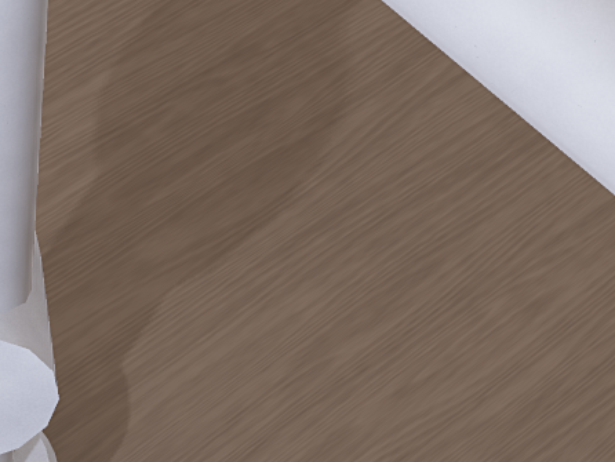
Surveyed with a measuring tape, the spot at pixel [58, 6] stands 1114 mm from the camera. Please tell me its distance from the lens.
1114 mm
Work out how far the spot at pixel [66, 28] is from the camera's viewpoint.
1104 mm
